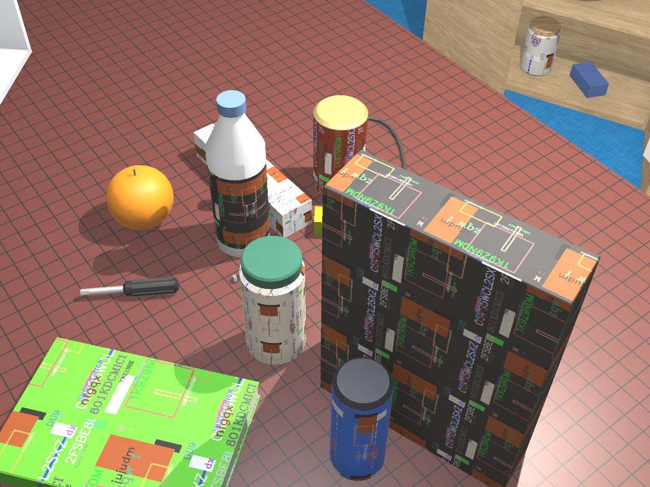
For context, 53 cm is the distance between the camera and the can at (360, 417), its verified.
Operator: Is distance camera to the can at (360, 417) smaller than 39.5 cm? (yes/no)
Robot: no
